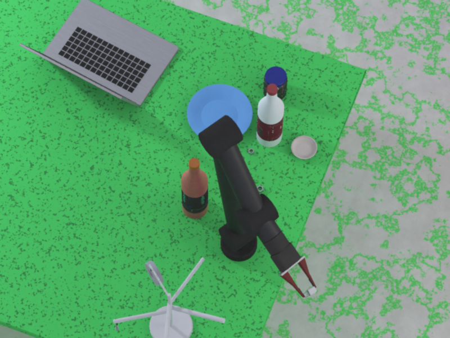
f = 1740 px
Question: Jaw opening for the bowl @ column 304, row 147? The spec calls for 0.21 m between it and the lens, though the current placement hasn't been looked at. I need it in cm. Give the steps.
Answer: Depth ≈ 516.8 cm
Opposite edges: (291, 147), (316, 147)
Apparent size = 316 - 291 = 25 px
True size = depth * apparent size / focal length = 516.8 * 25 / 1740 = 7.4 cm
